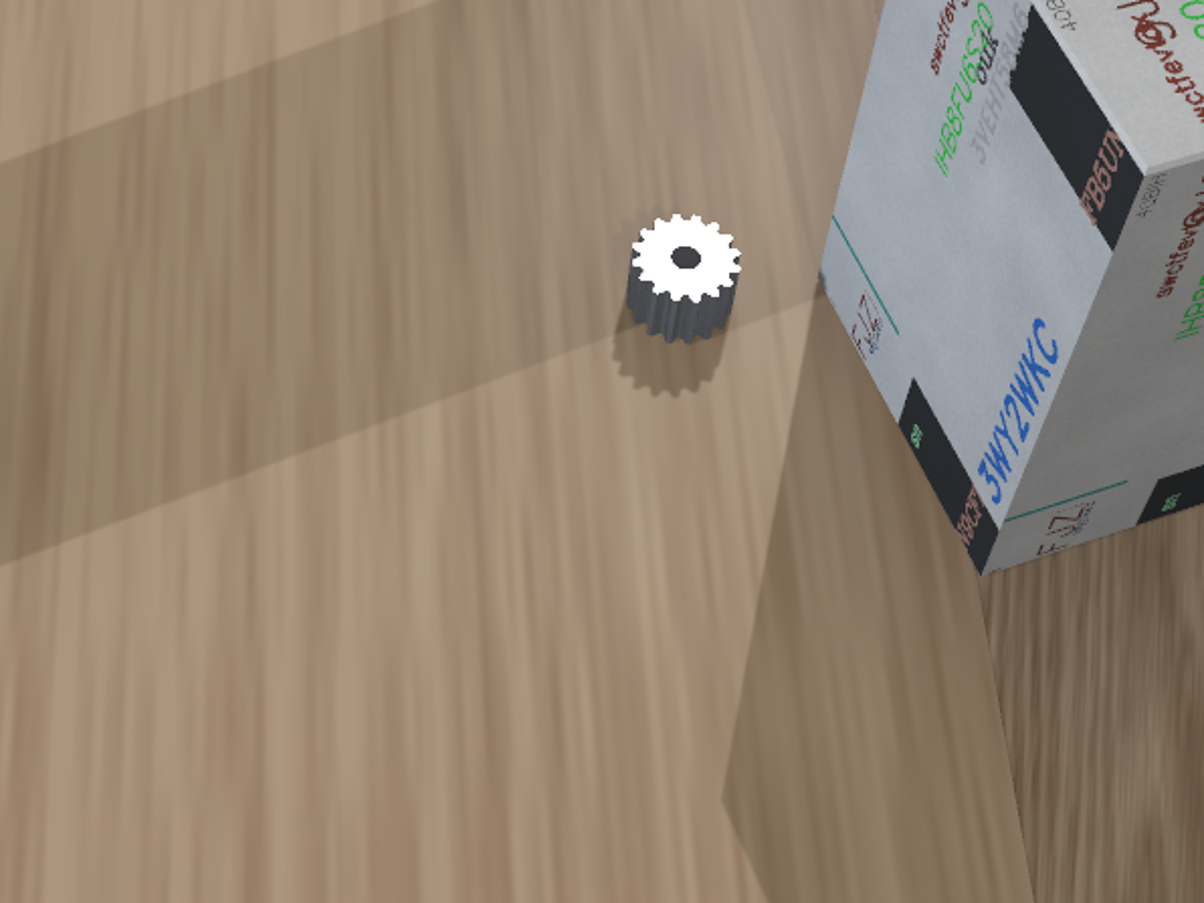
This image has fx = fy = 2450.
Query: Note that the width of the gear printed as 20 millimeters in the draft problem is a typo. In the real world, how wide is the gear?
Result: 22 millimeters
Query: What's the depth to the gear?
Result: 488 millimeters
